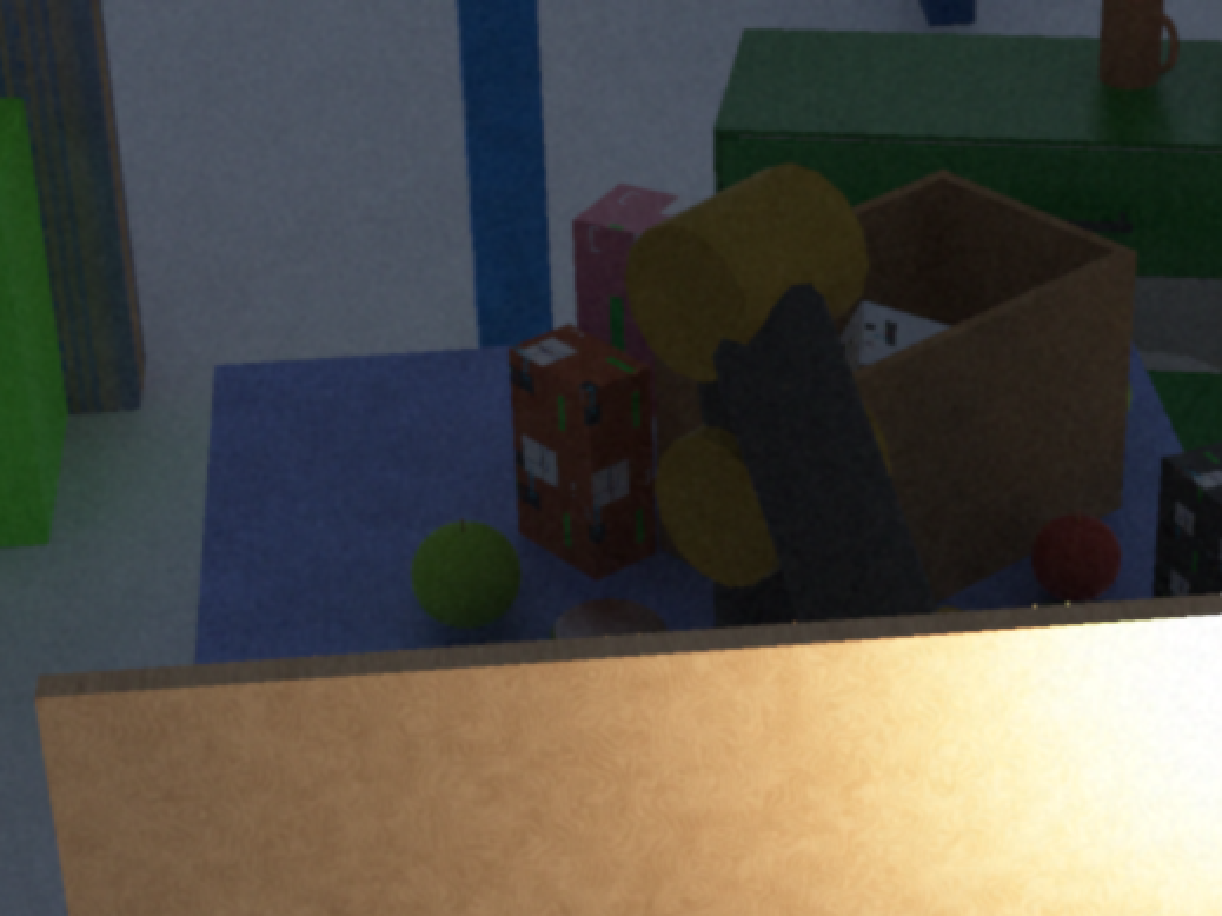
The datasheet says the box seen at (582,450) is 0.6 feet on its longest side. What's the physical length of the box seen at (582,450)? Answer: 0.6 feet
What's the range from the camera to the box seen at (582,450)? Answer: 7.5 feet
